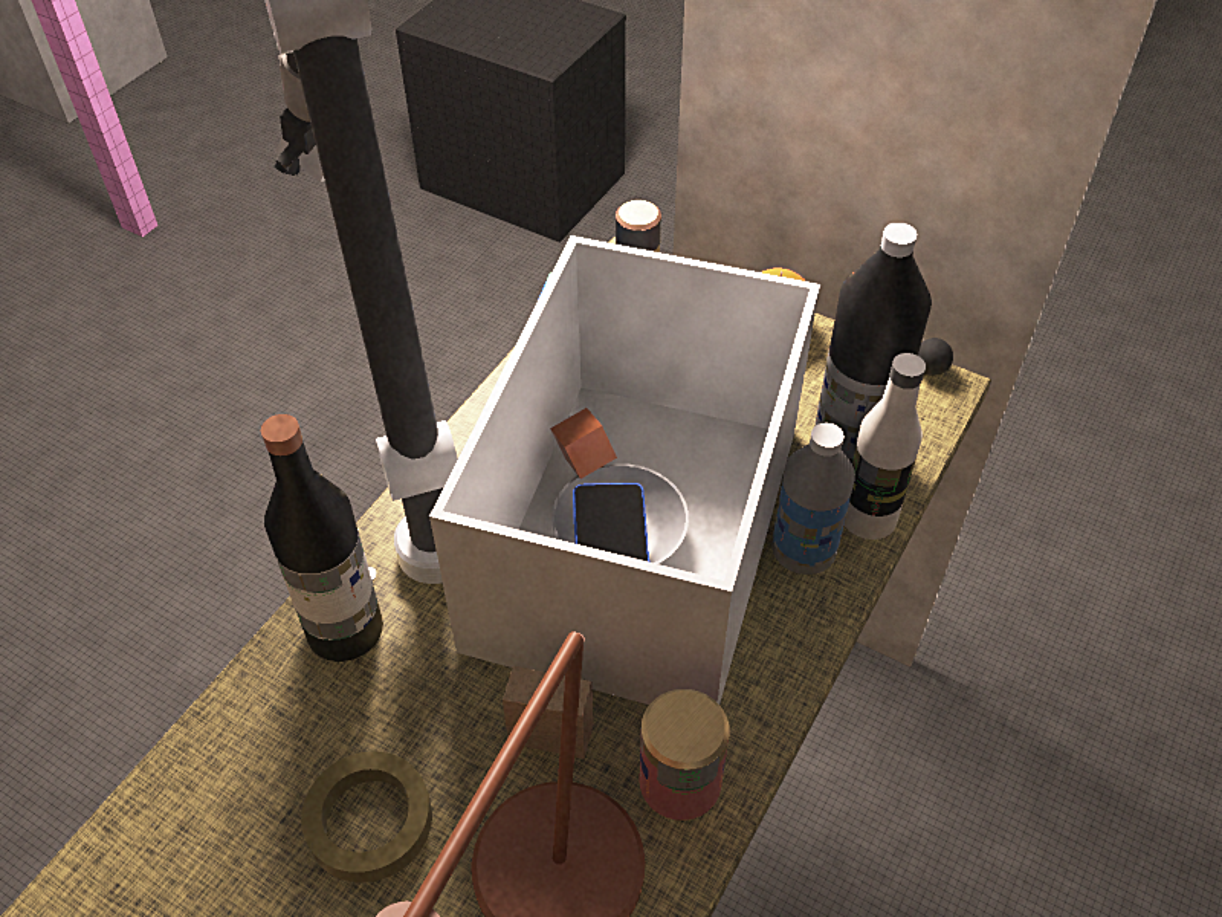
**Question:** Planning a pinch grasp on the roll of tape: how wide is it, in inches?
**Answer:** approx. 4.2in

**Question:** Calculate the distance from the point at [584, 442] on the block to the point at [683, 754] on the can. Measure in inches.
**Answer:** approx. 14.8in

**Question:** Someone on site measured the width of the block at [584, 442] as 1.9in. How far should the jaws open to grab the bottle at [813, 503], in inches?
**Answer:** approx. 2.6in

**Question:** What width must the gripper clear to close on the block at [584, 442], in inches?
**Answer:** 1.9in

